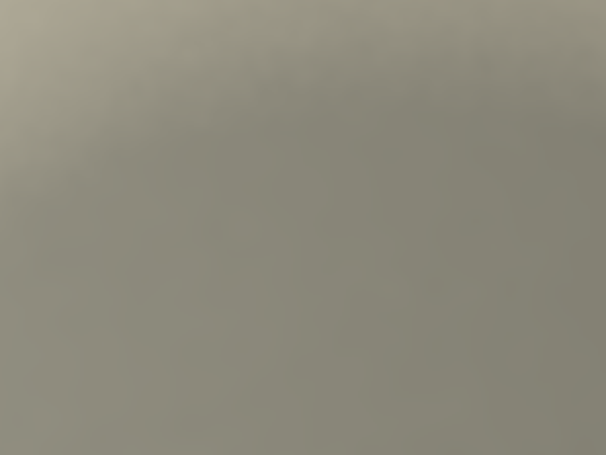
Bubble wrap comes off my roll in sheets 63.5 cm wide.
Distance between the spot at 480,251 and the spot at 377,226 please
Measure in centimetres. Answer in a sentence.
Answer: It's about 0.9 cm.
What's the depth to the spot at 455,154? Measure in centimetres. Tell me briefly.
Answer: Around 25.7 cm.
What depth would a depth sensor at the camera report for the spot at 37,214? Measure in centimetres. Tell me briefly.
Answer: 25.4 cm, roughly.
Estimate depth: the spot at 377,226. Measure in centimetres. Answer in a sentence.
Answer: It's roughly 25.4 cm from the lens.
